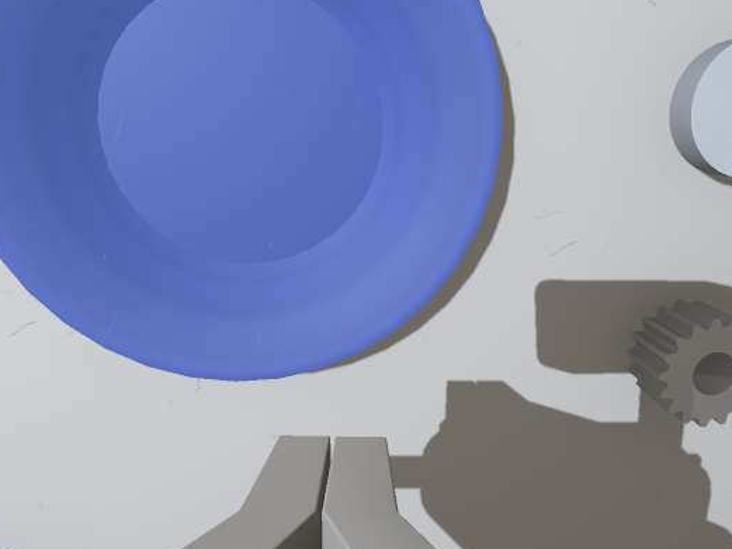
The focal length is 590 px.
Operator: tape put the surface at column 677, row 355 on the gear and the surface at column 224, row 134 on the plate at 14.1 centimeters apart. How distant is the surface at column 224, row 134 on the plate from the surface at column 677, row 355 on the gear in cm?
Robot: 14.1 centimeters
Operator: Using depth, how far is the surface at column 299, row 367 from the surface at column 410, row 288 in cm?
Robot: 3.7 centimeters
